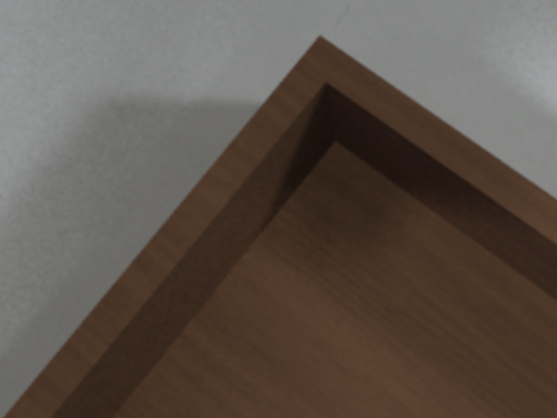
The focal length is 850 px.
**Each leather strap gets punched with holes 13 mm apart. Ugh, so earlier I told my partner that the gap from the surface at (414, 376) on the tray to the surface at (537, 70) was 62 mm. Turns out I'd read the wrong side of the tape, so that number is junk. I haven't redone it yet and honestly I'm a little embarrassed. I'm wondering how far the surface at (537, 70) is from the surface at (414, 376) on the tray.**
84 mm.

